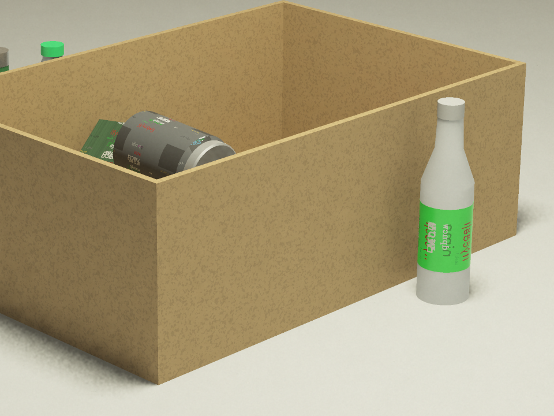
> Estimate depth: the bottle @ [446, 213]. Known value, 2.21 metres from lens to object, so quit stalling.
2.21 metres
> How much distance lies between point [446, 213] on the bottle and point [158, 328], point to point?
0.38 metres
